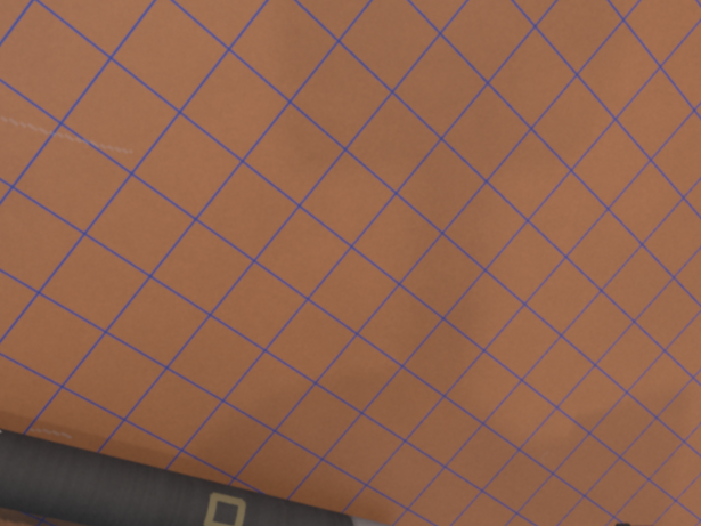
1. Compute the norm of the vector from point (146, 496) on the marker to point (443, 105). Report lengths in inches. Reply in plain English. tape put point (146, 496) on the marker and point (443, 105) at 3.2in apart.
3.2in
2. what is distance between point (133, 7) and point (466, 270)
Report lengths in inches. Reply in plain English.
2.8in
